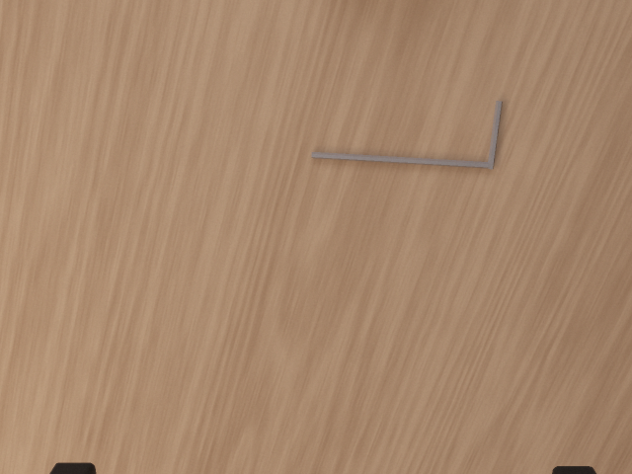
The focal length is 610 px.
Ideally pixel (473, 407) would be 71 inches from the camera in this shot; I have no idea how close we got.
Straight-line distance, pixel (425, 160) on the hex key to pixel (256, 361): 5 inches.
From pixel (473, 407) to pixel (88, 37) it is 10 inches.
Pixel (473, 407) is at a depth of 13 inches.
